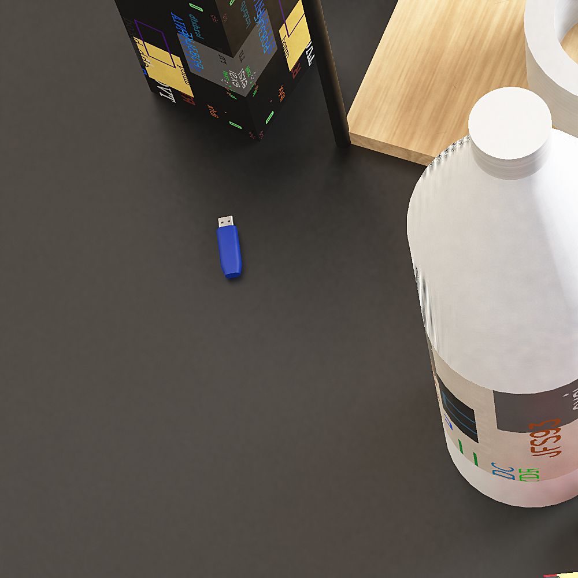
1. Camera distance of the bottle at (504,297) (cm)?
Its depth is about 73.2cm.
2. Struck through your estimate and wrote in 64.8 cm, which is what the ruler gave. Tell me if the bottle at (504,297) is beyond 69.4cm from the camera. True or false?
False
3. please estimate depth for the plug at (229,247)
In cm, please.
90.5cm from the camera.
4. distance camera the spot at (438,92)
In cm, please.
The depth is 91.9cm.
